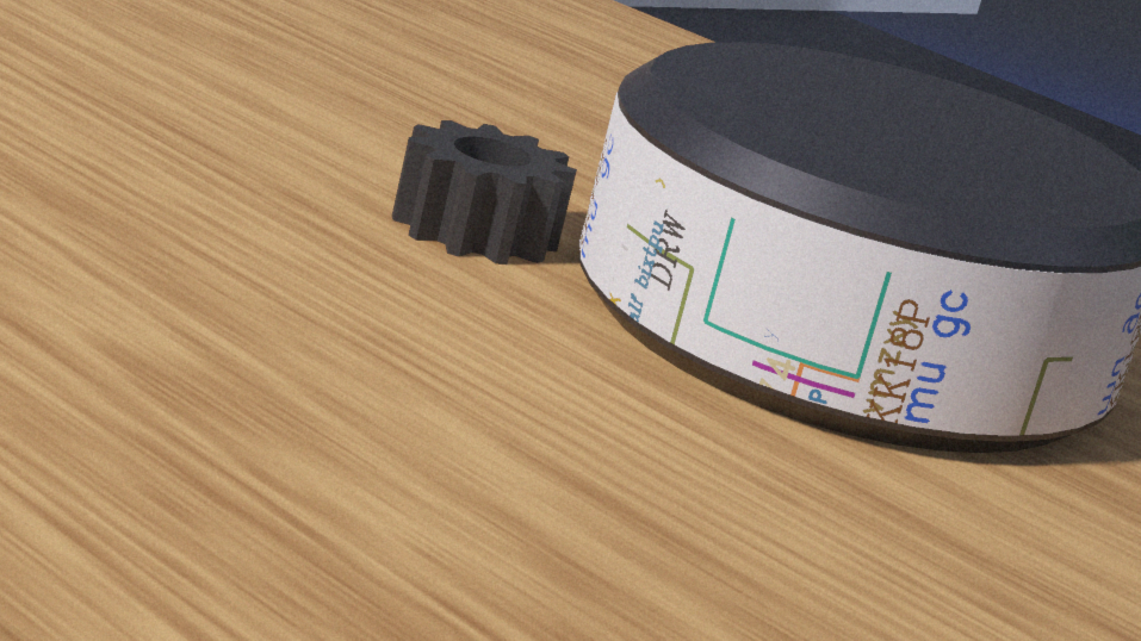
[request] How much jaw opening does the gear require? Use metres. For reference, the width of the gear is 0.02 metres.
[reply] For the gear, the width is 0.02 metres.
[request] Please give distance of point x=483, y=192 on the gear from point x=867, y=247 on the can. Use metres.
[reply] The 3D distance between point x=483, y=192 on the gear and point x=867, y=247 on the can comes to 0.051 metres.
